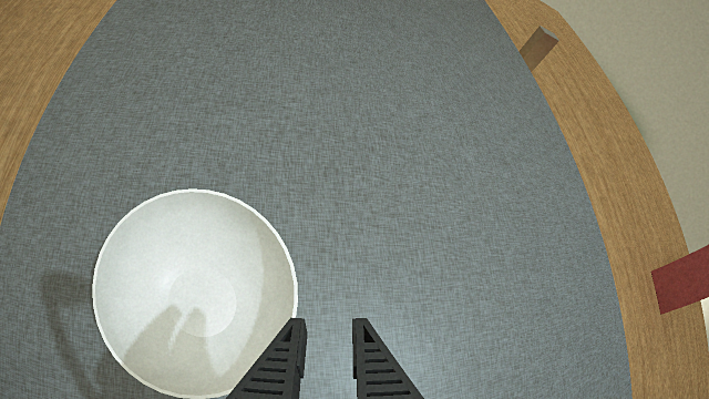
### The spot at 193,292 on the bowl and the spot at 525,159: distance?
23.2 inches

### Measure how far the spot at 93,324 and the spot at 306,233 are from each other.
10.4 inches

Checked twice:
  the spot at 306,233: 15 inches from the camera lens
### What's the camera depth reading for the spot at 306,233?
15 inches

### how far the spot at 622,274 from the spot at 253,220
97.2 inches

